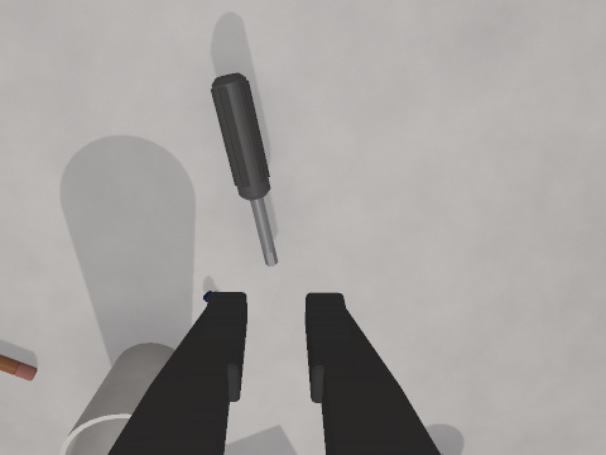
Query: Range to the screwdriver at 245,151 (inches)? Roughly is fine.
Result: Approx. 11 inches
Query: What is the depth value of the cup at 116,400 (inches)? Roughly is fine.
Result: Approx. 11 inches
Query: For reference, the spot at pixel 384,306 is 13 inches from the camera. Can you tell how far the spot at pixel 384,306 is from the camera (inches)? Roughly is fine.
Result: 13 inches
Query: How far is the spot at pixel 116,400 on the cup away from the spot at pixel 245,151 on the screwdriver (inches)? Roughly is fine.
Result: Approx. 6 inches
